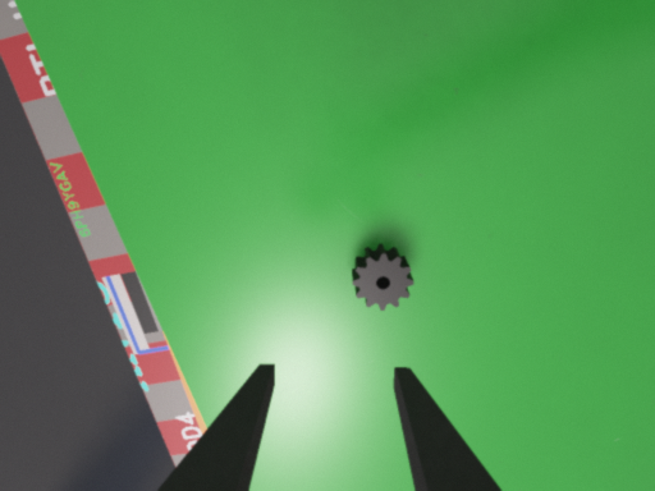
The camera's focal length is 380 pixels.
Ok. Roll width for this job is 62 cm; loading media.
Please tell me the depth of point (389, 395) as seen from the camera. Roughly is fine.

22 cm

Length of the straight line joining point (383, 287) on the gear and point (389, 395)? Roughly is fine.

8 cm

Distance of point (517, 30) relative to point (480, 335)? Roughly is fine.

15 cm

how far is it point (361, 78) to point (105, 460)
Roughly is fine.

134 cm

